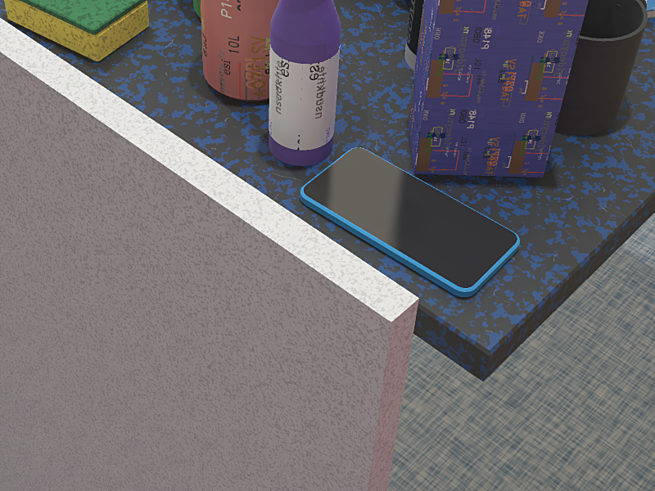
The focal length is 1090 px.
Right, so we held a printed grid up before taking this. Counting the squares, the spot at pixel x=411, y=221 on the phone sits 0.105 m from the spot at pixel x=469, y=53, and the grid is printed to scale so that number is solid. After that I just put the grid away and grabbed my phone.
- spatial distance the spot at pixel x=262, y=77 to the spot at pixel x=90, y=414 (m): 0.257
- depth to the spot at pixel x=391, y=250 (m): 0.644
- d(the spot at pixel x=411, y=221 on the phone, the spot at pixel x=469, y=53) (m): 0.105
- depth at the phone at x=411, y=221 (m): 0.66
